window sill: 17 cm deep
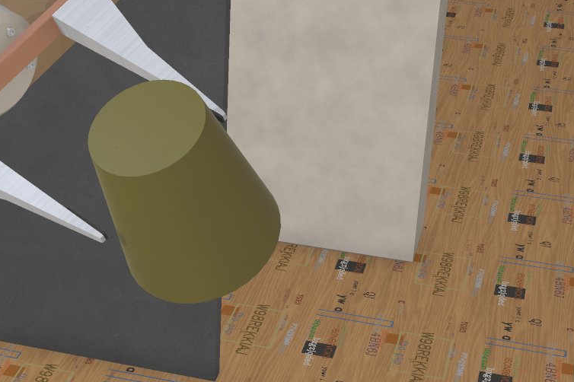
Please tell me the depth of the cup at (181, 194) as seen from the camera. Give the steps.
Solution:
Actual size: about 6.4 cm
Endpoints: (110, 214), (251, 166)
Apparent size = sqrt((251 - 110)^2 + (214 - 166)^2) = 149 px
Focal length: about 1350 px
Distance from the camera = focal length * actual size / apparent size = 1350 * 6.4 / 149 = 58.0 cm
